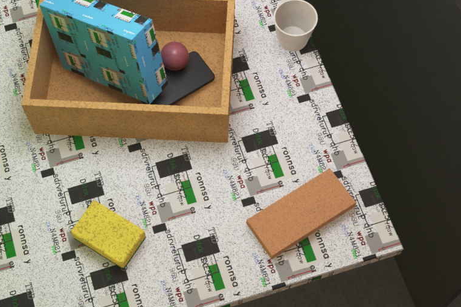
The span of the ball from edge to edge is 0.05 metres.
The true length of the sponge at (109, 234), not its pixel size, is 0.12 metres.
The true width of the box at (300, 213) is 0.09 metres.
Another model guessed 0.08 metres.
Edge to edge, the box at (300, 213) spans 0.09 metres.
